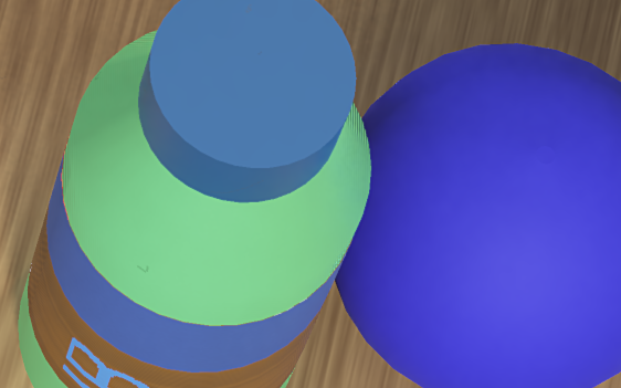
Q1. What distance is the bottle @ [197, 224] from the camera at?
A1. 29.4 inches

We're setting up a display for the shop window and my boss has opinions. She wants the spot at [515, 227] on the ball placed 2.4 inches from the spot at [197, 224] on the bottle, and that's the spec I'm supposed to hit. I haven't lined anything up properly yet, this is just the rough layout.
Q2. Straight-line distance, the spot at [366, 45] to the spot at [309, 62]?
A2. 4.7 inches

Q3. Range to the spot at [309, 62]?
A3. 29 inches

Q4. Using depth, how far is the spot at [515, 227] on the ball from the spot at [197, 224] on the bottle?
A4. 2.5 inches

